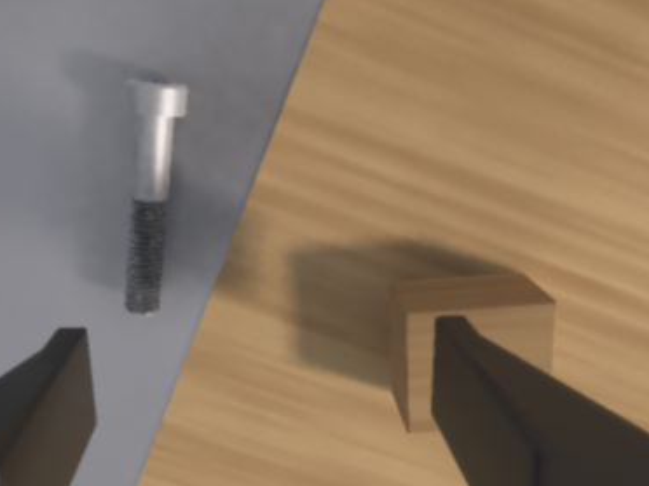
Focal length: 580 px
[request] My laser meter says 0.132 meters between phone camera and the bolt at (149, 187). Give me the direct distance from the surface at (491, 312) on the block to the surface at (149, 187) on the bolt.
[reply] approx. 0.085 meters
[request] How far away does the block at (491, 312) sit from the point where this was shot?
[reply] approx. 0.142 meters
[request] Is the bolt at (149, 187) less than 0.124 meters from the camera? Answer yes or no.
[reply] no
